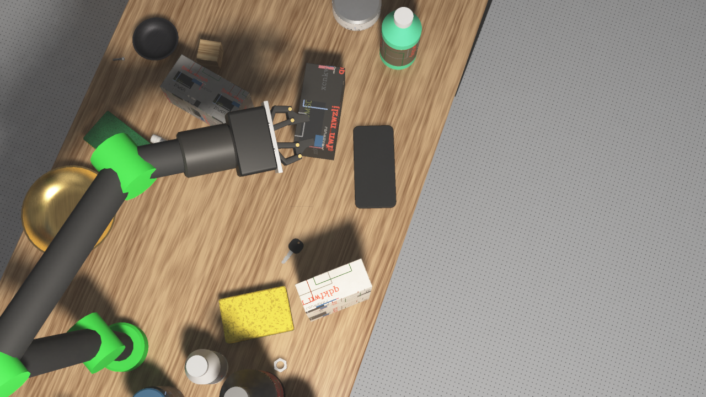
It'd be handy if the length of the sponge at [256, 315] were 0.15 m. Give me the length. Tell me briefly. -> Probably 0.11 m.
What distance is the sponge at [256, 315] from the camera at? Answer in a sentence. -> The depth is 1.27 m.
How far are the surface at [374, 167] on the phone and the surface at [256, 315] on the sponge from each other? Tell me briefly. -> Estimated: 0.31 m.
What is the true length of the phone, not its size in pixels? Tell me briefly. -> around 0.14 m
